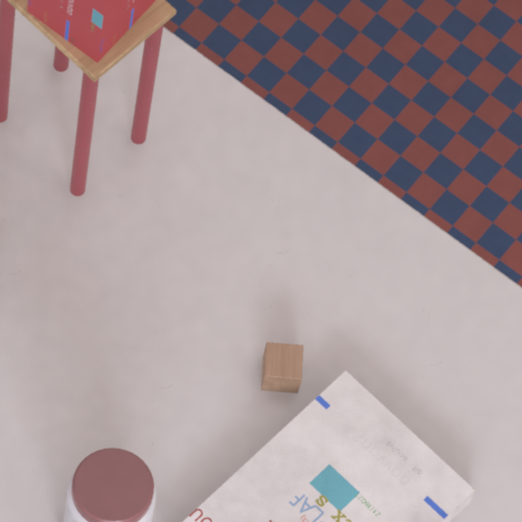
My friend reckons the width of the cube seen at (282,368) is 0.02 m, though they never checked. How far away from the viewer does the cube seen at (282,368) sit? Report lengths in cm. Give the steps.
True size ≈ 3.1 cm
Edges: (262, 366), (302, 369)
Size in the image = √((302 − 262)² + (369 − 366)²) = 40 px
Focal length ≈ 3440 px
Distance = focal length × true size ÷ size in the image = 3440 × 3.1 ÷ 40 = 266.6 cm
